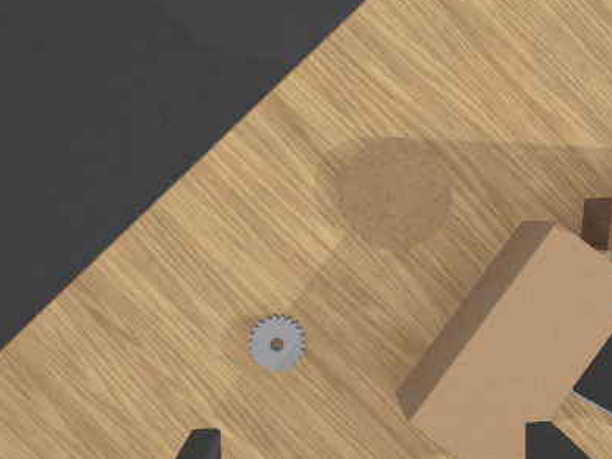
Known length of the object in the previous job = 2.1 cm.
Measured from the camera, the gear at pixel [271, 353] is 37.8 cm away.
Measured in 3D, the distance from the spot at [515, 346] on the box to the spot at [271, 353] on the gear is 17.3 cm.
